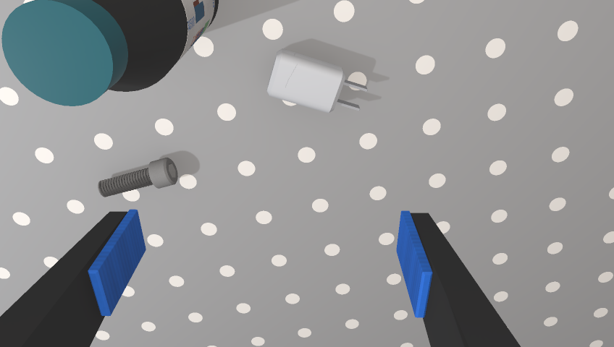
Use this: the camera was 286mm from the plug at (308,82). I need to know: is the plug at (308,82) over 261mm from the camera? Yes
